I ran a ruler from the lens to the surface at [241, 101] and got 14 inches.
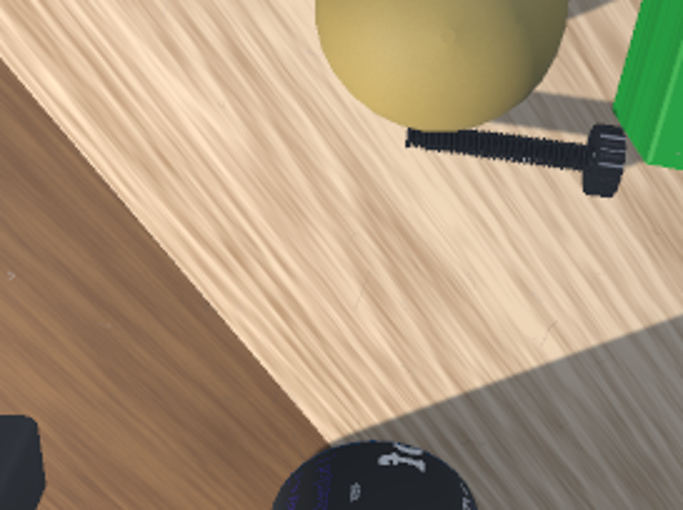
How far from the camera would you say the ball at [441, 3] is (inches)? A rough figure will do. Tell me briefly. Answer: The ball at [441, 3] sits 11 inches from the camera.
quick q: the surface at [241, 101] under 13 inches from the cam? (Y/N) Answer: N
